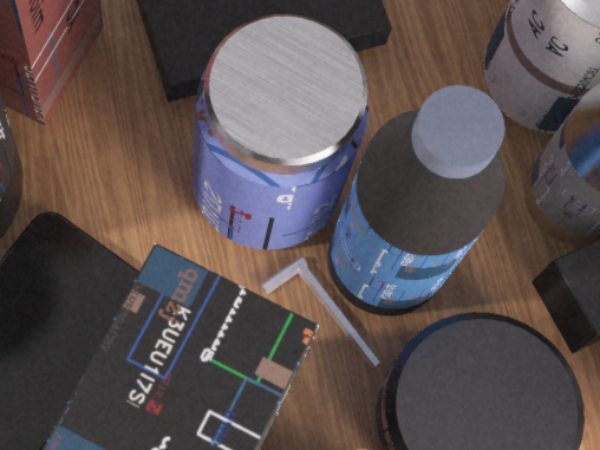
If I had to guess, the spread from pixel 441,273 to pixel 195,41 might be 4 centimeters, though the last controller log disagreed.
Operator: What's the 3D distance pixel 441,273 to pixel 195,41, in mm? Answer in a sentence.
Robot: I get 167 millimeters.
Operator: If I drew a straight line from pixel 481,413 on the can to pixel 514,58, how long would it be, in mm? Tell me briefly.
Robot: About 159 millimeters.
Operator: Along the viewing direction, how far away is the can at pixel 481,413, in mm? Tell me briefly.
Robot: 600 millimeters.
